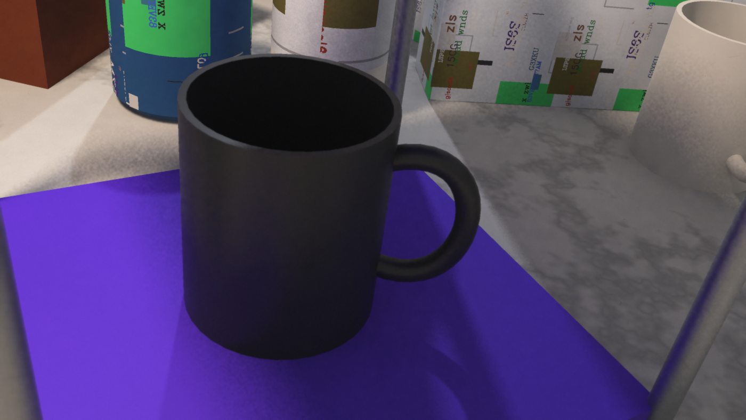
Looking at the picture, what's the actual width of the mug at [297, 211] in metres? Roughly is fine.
0.11 m
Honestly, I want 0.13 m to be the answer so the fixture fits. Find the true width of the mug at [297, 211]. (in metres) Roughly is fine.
0.11 m
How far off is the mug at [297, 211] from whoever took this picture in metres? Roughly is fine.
0.25 m
